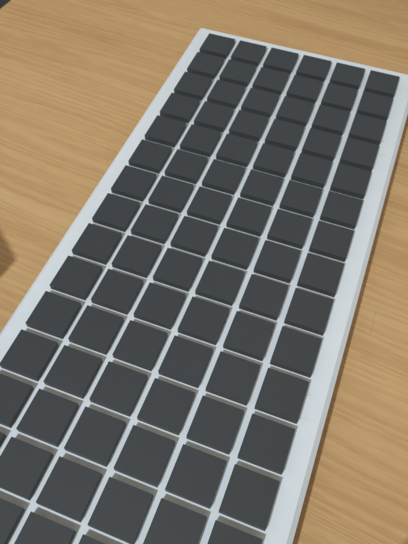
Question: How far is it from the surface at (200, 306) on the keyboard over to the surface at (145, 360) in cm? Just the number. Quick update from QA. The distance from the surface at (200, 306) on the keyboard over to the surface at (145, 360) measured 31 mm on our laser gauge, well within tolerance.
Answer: 3.1

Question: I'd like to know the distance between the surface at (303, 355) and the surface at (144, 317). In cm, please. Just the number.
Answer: 6.3

